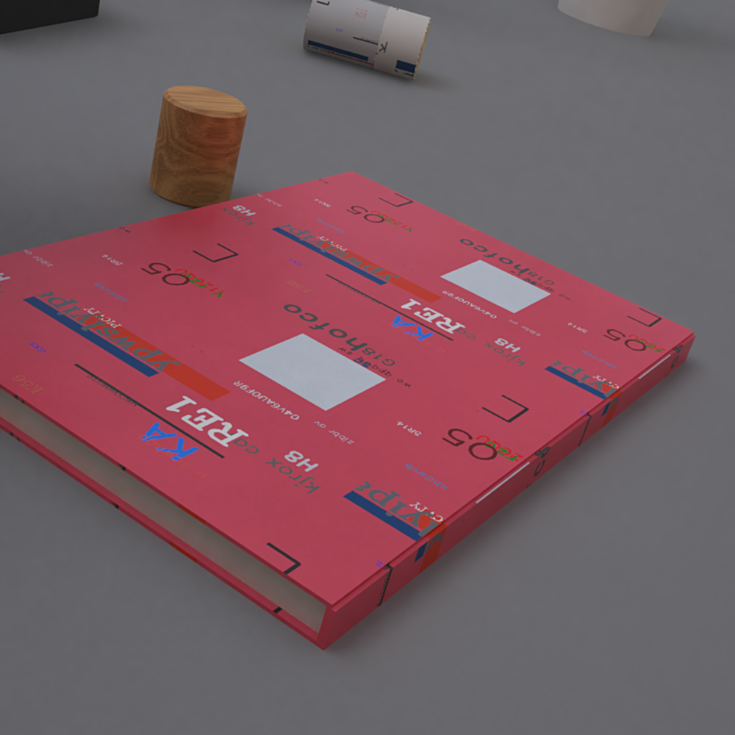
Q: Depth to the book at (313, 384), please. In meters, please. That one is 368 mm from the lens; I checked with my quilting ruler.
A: 0.368 m from the camera.
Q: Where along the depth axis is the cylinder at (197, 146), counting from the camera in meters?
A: That's 0.492 m.
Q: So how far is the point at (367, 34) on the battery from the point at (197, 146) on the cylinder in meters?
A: I get 0.326 m.
